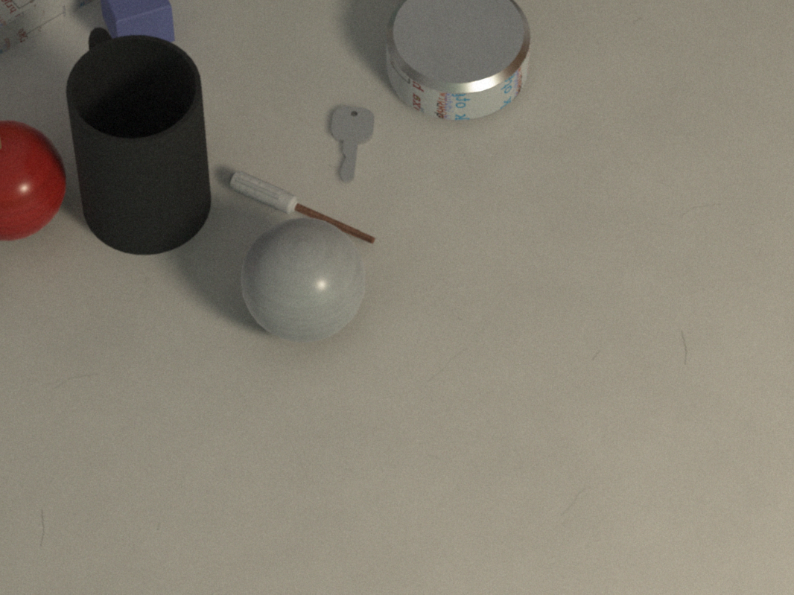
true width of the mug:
0.07 m.
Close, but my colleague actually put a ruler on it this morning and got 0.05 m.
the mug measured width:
0.05 m.
